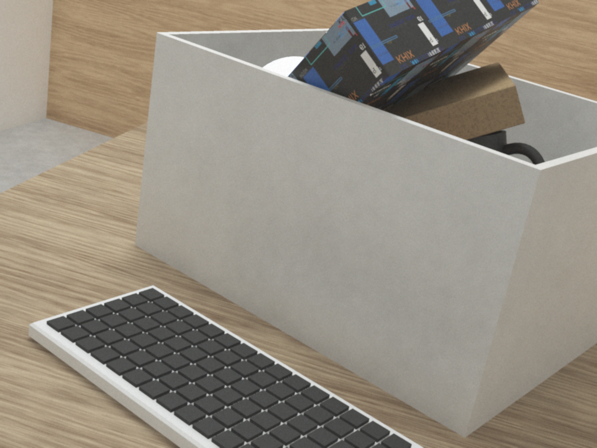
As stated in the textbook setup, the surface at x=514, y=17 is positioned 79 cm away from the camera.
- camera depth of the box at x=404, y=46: 68.1 cm
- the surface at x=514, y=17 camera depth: 79 cm
